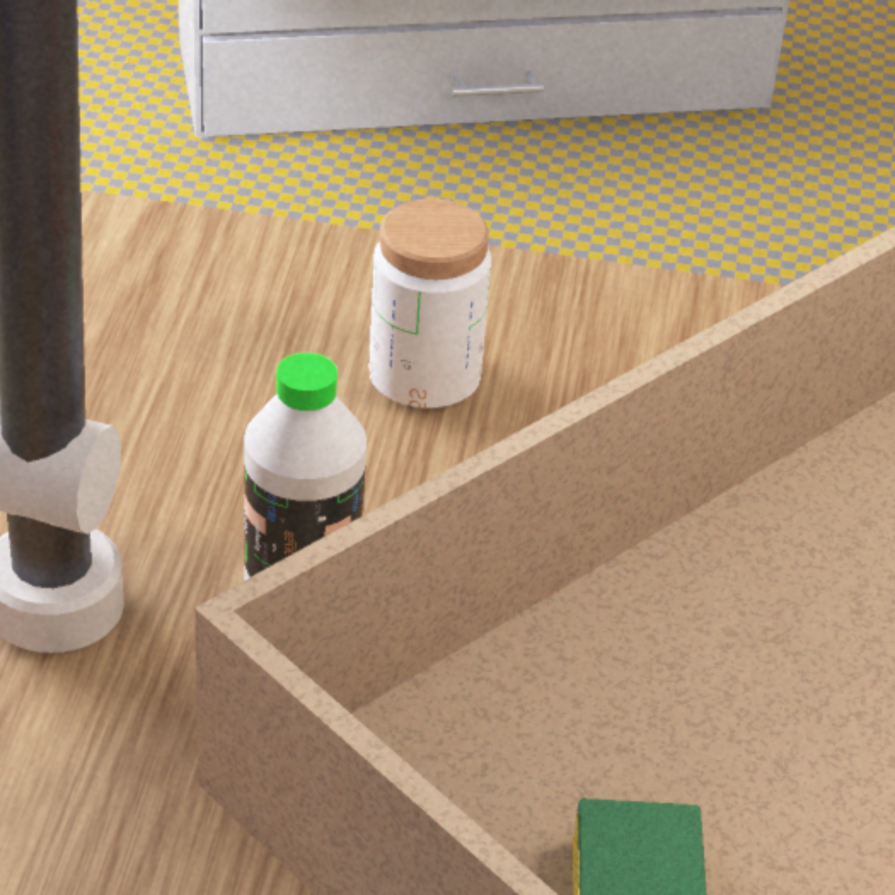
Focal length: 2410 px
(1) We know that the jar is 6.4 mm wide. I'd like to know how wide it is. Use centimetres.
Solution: 6.4 mm can't be right. It looks like about 6.4 centimeters.
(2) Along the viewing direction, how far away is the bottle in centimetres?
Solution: 119.1 centimeters
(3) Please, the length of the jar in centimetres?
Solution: 11.7 centimeters
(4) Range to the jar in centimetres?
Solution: 133 centimeters
